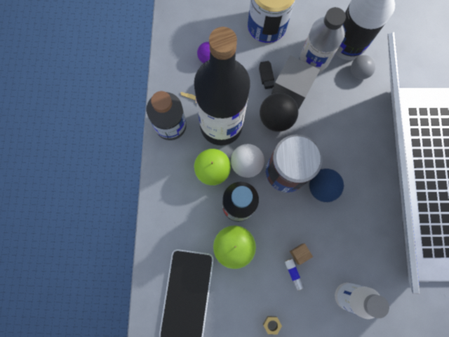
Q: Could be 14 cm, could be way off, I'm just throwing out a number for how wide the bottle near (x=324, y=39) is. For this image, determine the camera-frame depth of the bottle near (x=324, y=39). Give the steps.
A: Physical span ≈ 5.2 cm
Edges: (310, 30), (338, 46)
Span in pixels = √((338 − 310)² + (46 − 30)²) = 32 px
Focal length ≈ 410 px
Distance from the camera = focal length × physical span / span in pixels = 410 × 5.2 / 32 = 66.6 cm
